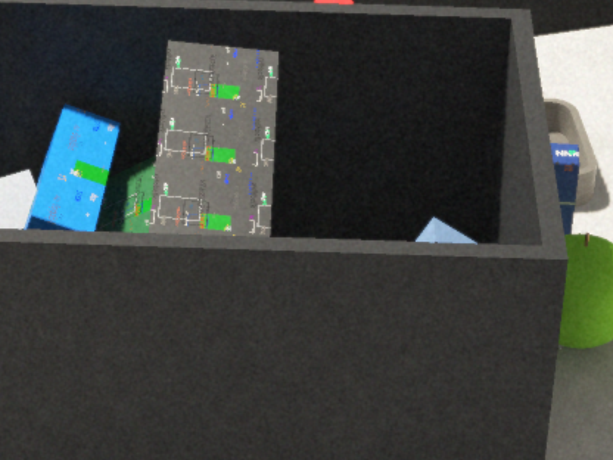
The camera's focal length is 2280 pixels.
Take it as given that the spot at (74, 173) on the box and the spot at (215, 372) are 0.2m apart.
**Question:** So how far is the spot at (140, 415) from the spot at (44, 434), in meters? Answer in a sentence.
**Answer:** Measured point to point, the spot at (140, 415) and the spot at (44, 434) are 0.06m apart.

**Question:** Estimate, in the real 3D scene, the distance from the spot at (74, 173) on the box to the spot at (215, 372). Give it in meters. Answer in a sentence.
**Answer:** The straight-line distance between the spot at (74, 173) on the box and the spot at (215, 372) is 0.2m.

